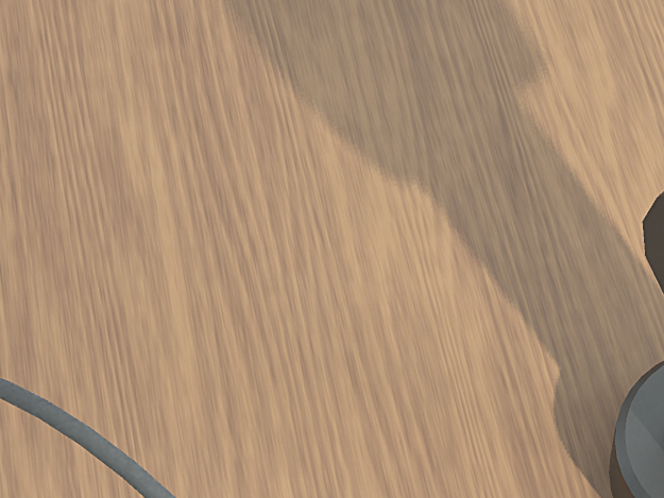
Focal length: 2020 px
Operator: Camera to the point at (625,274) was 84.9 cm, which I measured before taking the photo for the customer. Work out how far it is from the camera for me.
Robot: In camera coordinates, the point at (625,274) has a depth of 84.9 cm.
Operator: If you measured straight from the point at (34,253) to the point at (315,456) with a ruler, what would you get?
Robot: Taking depth into account, the point at (34,253) and the point at (315,456) are 15.6 cm apart.
